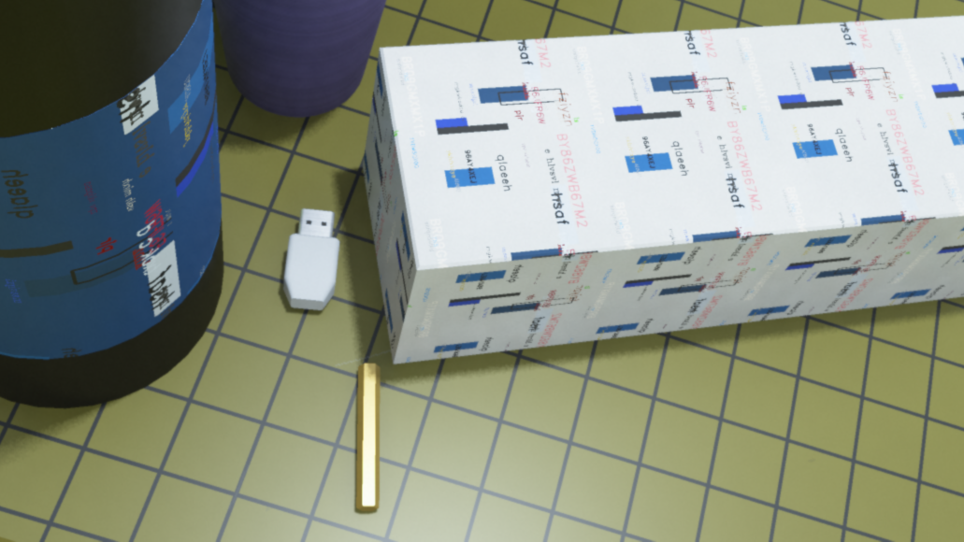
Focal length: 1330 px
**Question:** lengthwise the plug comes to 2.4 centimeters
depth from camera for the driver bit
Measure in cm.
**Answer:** 29.2 centimeters

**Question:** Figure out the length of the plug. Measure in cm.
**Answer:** 2.4 centimeters

